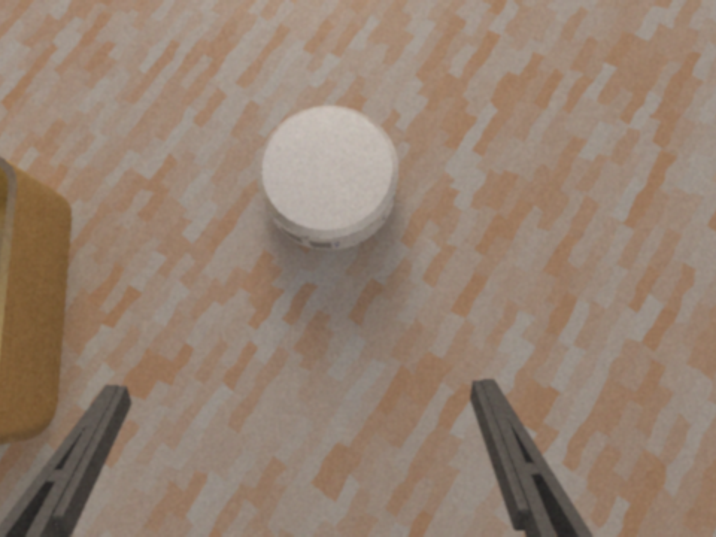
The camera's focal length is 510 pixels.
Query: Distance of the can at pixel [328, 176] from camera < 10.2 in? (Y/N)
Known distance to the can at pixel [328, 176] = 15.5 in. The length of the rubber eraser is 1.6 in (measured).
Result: N
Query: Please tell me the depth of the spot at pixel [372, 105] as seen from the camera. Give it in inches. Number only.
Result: 18.1
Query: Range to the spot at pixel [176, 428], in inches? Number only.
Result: 15.6
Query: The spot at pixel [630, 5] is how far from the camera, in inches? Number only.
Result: 18.8
